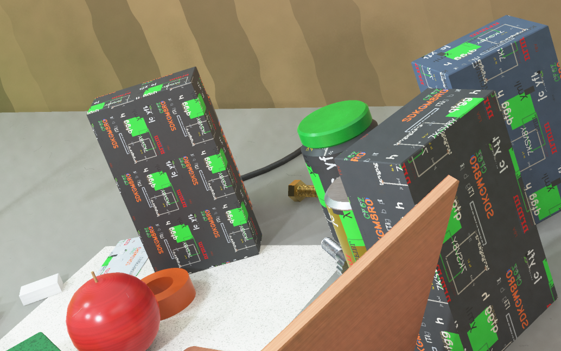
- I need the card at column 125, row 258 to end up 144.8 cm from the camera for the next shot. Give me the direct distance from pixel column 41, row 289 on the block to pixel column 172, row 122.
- 24.6 cm
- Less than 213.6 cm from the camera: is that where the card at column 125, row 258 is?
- yep
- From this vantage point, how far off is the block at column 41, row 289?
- 132.4 cm
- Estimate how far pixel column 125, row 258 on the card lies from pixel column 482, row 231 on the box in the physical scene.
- 50.3 cm
